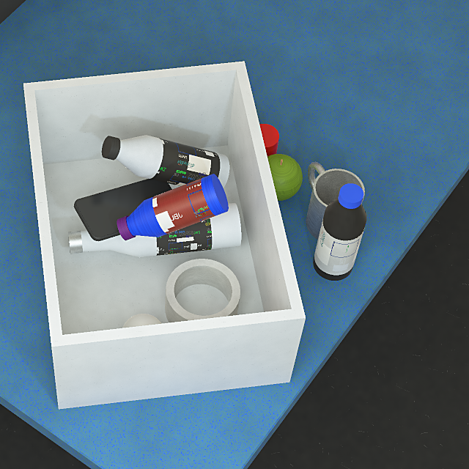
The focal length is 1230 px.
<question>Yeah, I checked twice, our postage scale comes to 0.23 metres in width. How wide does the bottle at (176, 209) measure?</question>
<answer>Around 0.05 metres</answer>
